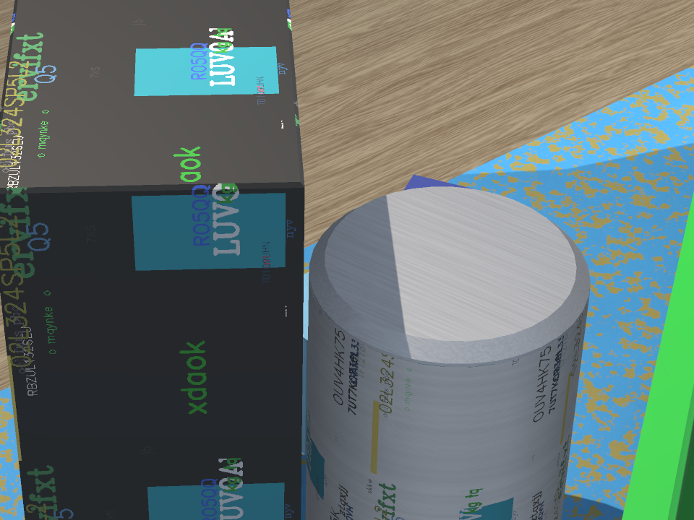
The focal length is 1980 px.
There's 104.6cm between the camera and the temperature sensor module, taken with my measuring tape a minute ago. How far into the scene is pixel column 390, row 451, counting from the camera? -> Around 51.4cm
